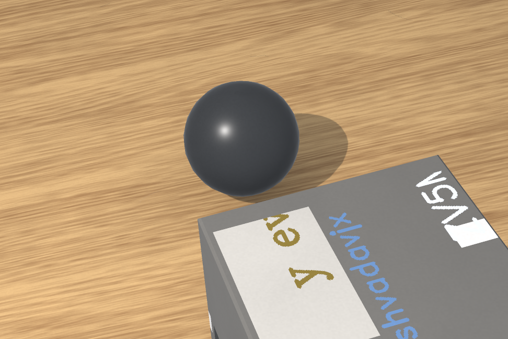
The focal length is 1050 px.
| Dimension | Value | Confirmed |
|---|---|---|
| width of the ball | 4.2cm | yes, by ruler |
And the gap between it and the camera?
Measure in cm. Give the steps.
Real size ~ 4.2 cm (as stated)
Endpoints: (184, 138), (299, 138)
Apparent size = 299 - 184 = 115 px
Depth = focal length * real size / apparent size = 1050 * 4.2 / 115 = 38.3 cm
